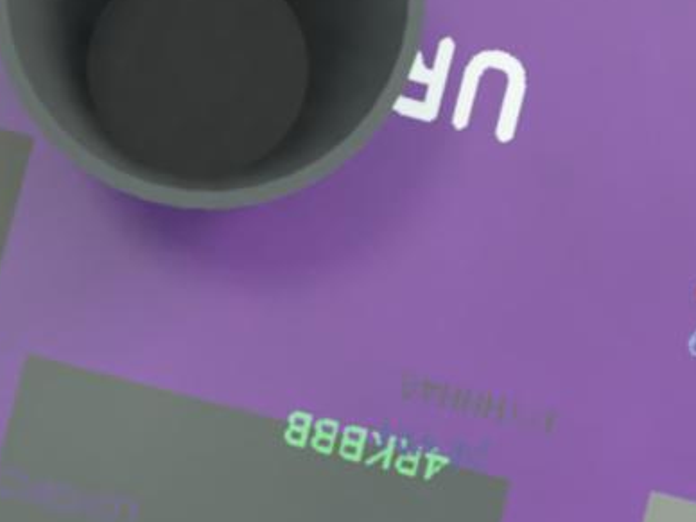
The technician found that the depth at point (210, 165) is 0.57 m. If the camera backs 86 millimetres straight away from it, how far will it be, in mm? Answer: 656 millimetres
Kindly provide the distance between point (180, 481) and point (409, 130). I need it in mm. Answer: About 116 millimetres
